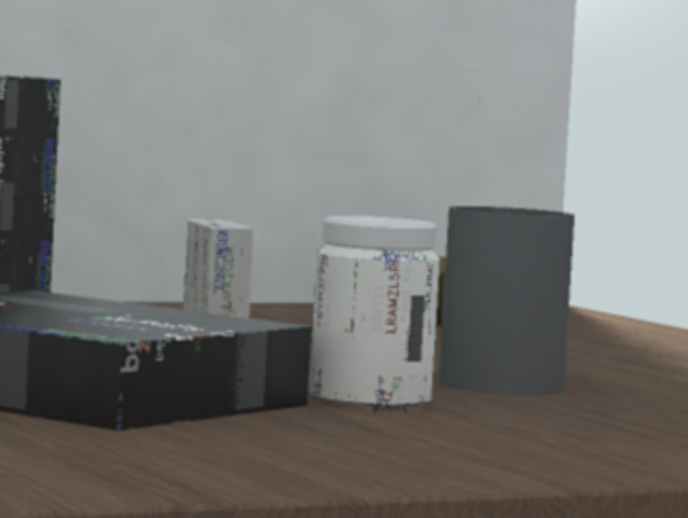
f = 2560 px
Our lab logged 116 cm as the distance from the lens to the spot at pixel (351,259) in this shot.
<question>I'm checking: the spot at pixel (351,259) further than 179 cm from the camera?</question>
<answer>No.</answer>
